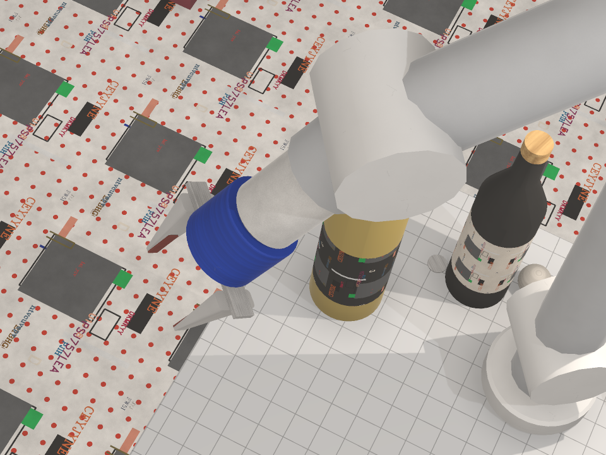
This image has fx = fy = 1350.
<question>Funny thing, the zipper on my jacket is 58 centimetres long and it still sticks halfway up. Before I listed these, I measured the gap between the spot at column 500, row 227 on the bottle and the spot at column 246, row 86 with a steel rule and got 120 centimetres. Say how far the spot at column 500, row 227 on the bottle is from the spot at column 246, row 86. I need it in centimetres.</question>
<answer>120 cm</answer>
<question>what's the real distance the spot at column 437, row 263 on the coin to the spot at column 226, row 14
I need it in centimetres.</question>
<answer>117 cm</answer>
